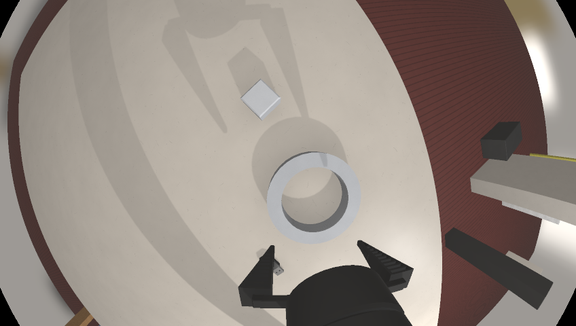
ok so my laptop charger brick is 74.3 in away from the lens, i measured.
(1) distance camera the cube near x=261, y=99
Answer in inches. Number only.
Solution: 7.5
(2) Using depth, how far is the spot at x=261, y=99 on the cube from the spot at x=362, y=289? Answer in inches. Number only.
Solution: 7.1
